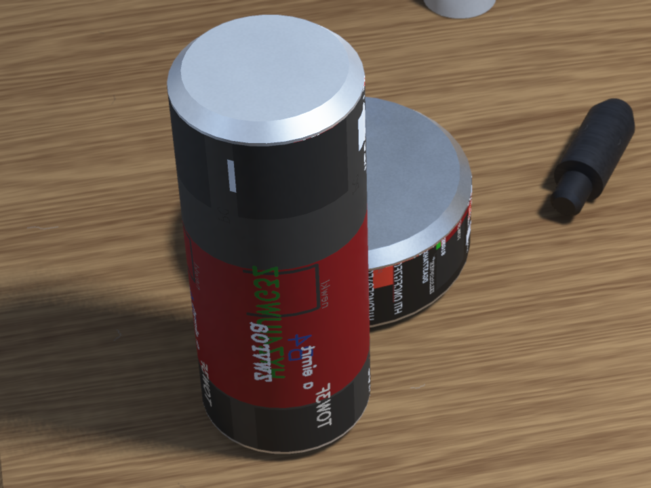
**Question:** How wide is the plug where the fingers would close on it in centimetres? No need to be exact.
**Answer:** Around 2 cm.

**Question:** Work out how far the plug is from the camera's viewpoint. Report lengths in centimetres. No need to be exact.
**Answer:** Around 65 cm.

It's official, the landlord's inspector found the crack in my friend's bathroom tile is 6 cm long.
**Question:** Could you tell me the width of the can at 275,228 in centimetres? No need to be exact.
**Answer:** Around 5 cm.

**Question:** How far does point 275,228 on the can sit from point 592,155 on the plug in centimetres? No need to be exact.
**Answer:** Around 18 cm.

